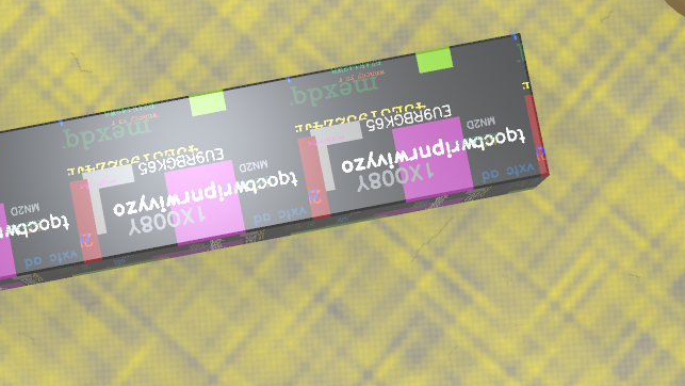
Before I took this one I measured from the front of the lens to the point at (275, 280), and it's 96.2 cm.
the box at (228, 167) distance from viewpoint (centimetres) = 91.4
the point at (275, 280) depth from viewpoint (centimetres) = 96.2
